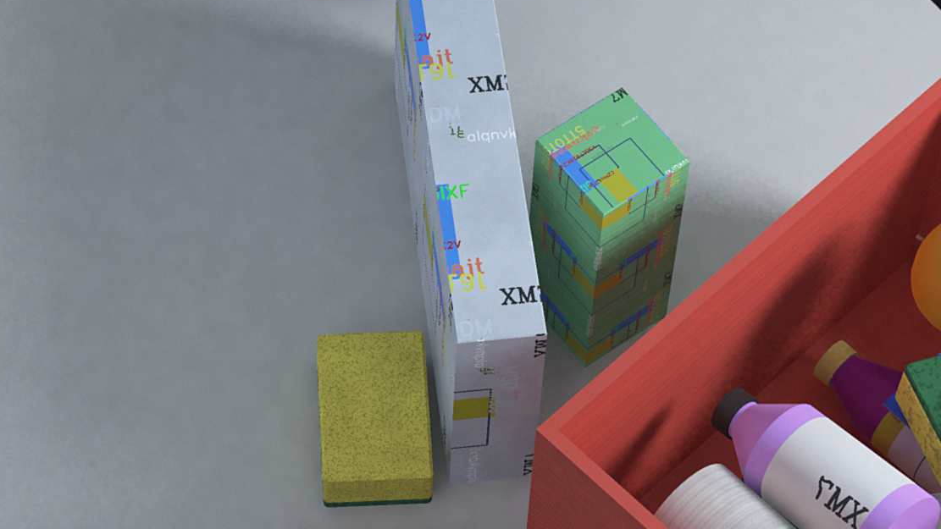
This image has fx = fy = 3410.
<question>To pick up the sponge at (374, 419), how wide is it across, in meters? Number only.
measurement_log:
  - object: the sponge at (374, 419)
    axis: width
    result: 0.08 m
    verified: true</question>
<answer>0.08</answer>
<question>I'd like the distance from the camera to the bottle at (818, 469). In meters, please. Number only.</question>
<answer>2.3</answer>
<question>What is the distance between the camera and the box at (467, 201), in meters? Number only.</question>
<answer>2.4</answer>
